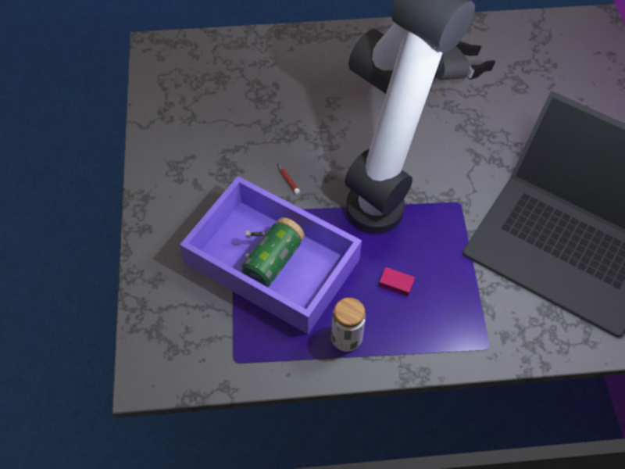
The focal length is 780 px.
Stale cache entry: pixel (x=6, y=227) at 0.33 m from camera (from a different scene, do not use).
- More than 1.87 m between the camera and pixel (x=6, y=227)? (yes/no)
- yes
